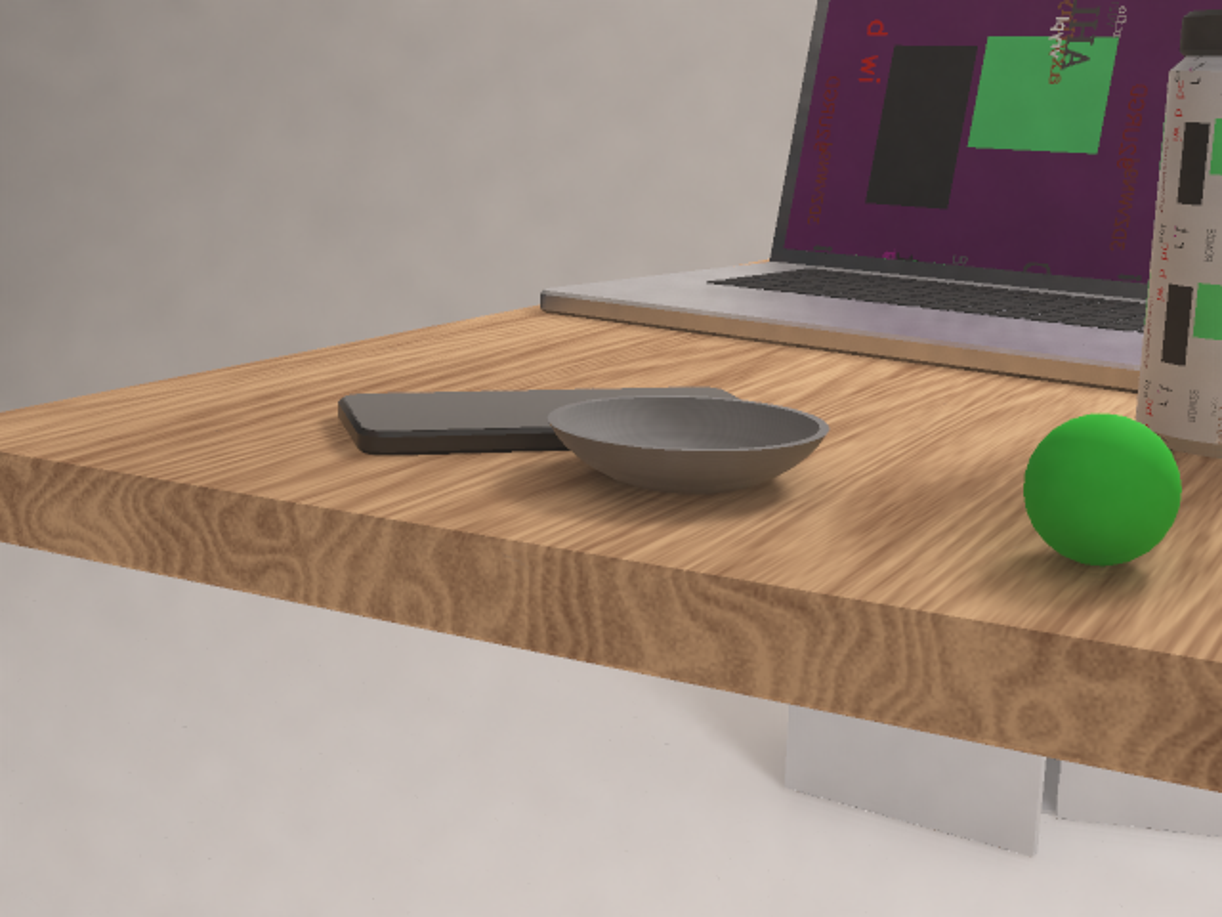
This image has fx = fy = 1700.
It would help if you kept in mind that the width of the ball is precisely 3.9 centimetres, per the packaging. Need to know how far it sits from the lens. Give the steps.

Real size ~ 3.9 cm, as given
Opposite edges: (1024, 489), (1180, 489)
Size in the image = 1180 - 1024 = 156 px
Depth = focal length * real size / size in the image = 1700 * 3.9 / 156 = 42.5 cm
